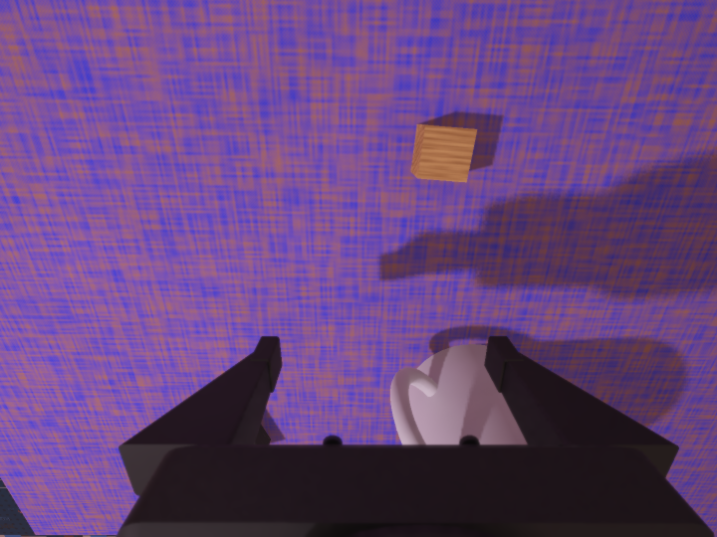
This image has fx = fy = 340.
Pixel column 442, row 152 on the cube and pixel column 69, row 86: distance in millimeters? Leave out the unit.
188

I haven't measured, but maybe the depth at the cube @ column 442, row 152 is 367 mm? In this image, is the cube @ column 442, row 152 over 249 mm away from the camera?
no

